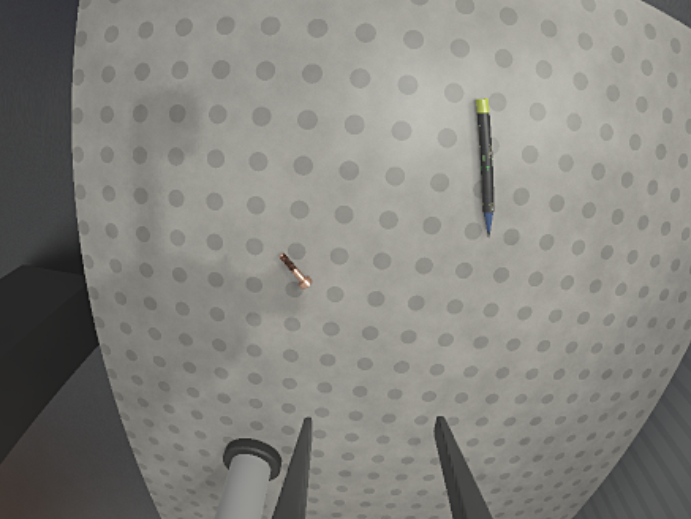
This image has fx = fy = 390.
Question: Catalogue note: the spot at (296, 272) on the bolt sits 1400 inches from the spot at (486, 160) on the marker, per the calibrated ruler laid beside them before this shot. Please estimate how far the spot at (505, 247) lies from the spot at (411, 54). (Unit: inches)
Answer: 8.7 inches or so.

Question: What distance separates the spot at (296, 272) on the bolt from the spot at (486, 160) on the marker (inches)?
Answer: It looks closer to 8.7 inches, so I'd double-check that 1400 inches.

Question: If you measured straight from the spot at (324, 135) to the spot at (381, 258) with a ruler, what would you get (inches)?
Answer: Close to 5.5 inches.

